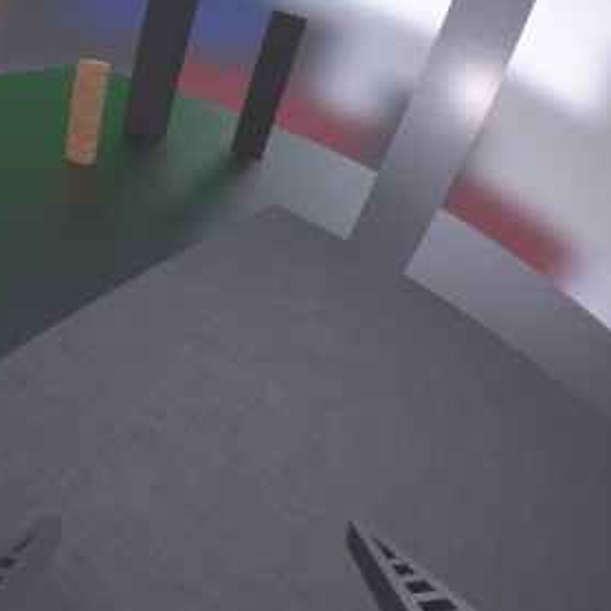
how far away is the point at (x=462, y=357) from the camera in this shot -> ~794 millimeters.
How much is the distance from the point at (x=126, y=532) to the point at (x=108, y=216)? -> ~1879 millimeters.
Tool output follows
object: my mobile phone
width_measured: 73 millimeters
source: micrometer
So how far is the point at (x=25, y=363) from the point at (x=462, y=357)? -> ~679 millimeters.
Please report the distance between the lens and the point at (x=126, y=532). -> ~327 millimeters.
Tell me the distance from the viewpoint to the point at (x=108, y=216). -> ~1954 millimeters.
